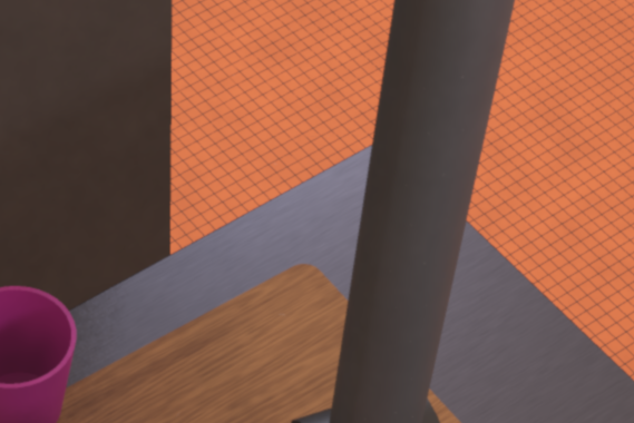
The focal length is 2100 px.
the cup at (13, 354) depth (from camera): 1333 millimetres
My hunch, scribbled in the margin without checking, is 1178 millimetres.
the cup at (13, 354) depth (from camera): 1333 millimetres
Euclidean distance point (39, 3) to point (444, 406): 476 millimetres
